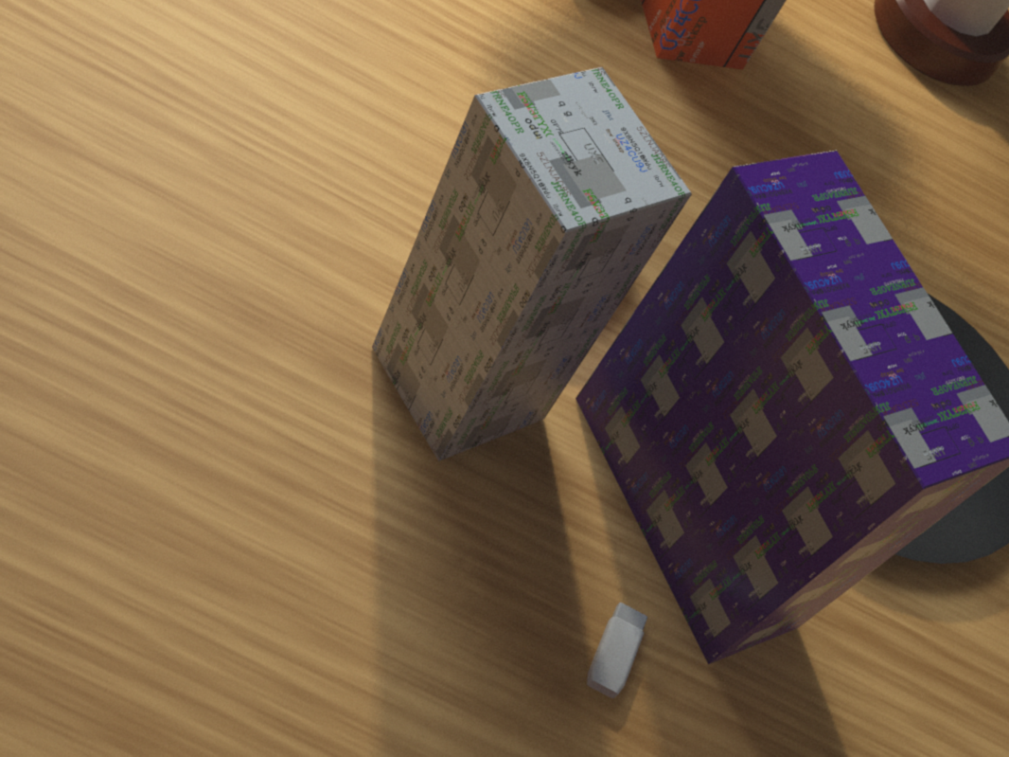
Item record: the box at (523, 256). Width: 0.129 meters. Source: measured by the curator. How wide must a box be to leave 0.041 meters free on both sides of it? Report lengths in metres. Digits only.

0.211

